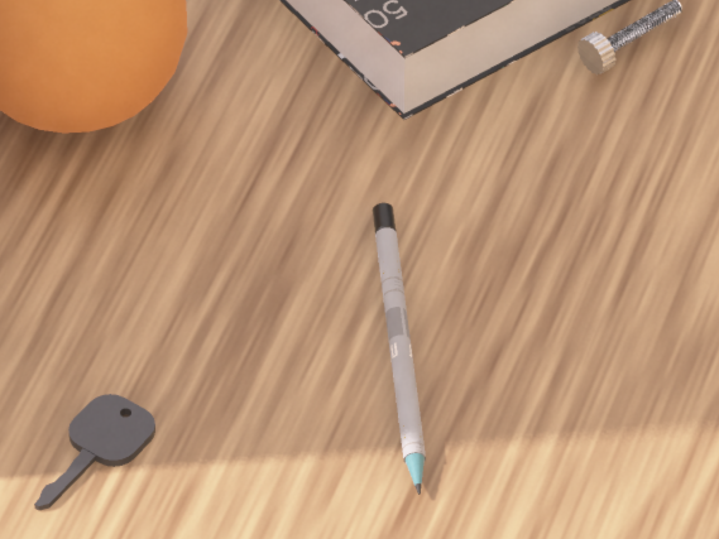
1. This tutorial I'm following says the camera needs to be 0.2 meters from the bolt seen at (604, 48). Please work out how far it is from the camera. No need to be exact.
1.5 meters.
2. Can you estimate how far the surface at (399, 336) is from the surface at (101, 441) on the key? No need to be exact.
0.1 meters.
